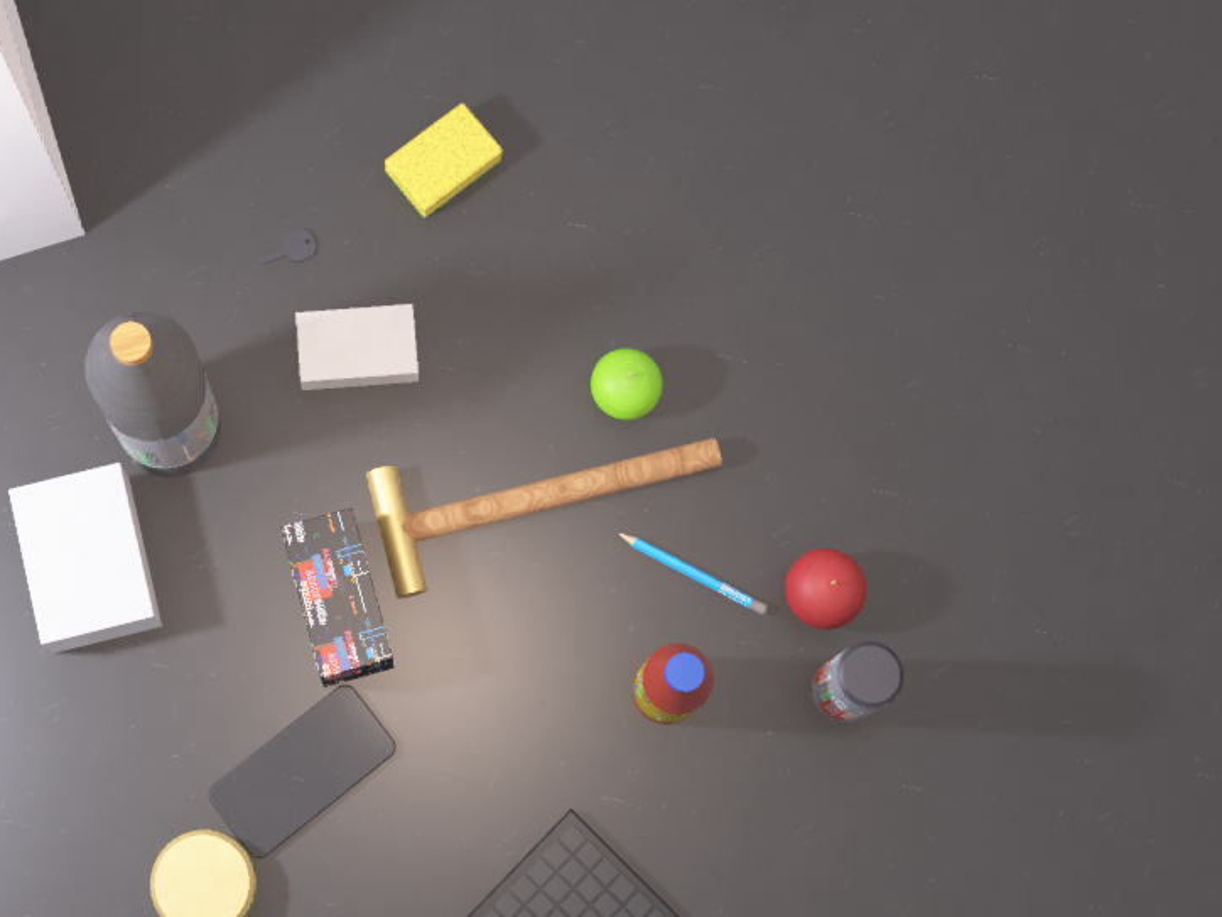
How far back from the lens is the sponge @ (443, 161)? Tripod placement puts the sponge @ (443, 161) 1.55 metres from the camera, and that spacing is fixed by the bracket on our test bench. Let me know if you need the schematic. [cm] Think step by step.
Depth ≈ 155.0 cm (given)
There's nothing to calculate: the depth is 155.0 cm.
